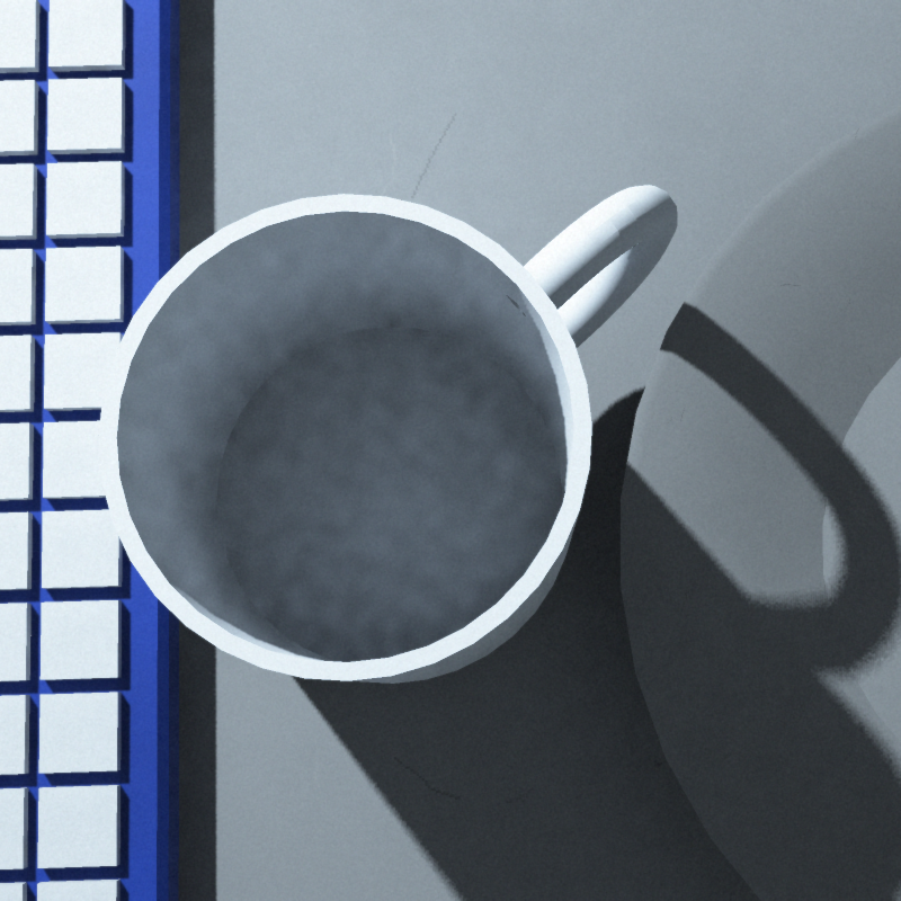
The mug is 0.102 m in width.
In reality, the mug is 0.102 m wide.
